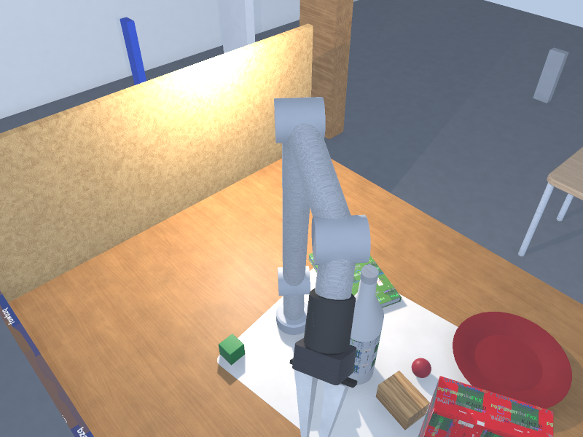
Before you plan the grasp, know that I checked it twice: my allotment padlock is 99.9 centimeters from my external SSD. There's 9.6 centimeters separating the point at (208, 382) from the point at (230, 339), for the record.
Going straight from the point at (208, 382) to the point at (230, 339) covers 9.6 centimeters.
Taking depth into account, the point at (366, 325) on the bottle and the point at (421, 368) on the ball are 20.4 centimeters apart.
